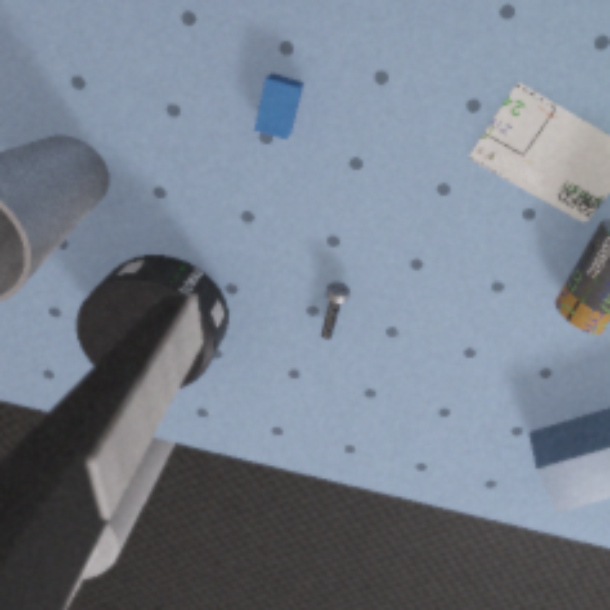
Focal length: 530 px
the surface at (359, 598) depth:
171.9 cm
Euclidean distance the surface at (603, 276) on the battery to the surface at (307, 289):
18.6 cm
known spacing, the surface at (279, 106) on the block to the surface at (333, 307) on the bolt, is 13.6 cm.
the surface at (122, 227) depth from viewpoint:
37.1 cm
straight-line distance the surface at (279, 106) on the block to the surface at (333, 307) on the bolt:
13.6 cm
